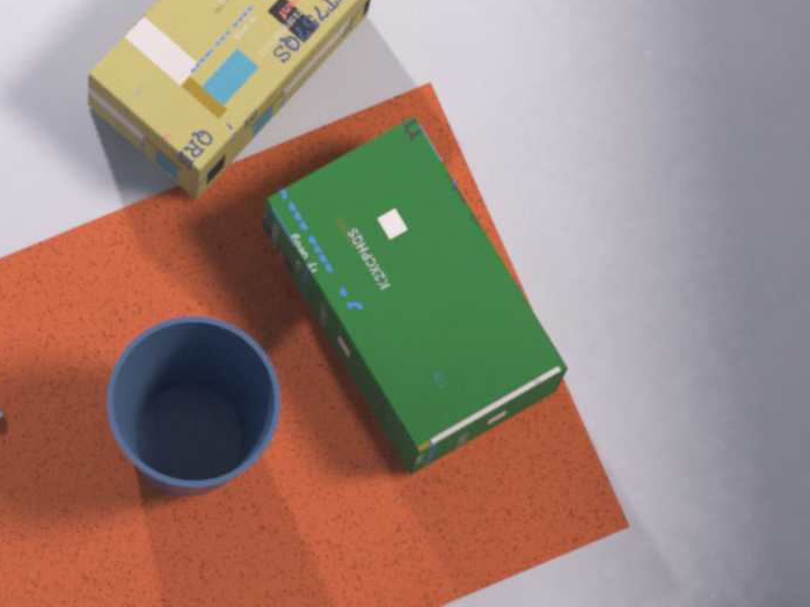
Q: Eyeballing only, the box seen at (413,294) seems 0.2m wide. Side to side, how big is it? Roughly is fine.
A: Around 0.1m across.
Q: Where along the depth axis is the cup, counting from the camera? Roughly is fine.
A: 2.7m.
